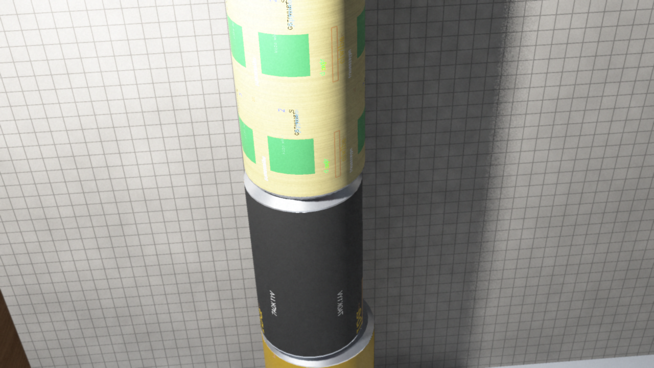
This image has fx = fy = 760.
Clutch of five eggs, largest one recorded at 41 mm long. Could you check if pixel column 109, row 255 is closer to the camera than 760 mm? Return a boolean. True
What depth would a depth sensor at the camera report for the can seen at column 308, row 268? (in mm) About 421 mm.
